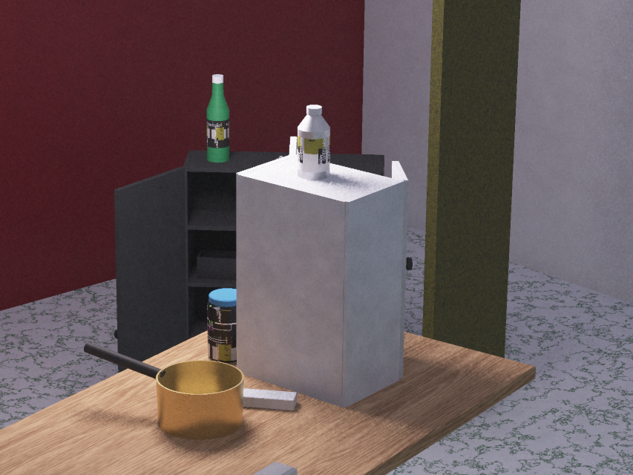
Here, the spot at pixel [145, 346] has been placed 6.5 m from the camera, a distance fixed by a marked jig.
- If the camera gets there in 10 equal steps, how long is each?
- 0.65 m.
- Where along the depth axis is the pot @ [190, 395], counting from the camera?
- 4.63 m.
